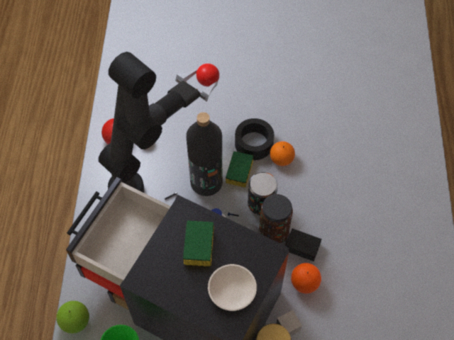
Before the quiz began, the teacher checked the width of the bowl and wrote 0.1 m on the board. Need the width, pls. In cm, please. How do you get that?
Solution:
Physical span = 10.0 cm, as given
No estimate is needed, so the answer is 10.0 cm.
